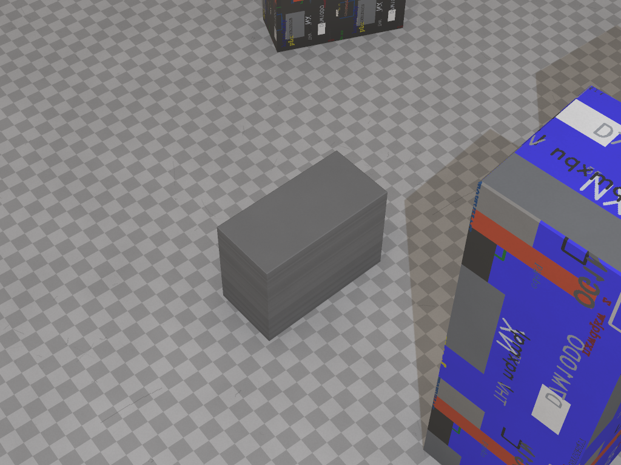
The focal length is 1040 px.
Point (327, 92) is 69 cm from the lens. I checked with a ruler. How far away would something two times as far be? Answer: That would be 138 cm.
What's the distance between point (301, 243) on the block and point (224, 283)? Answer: I get 6.4 cm.
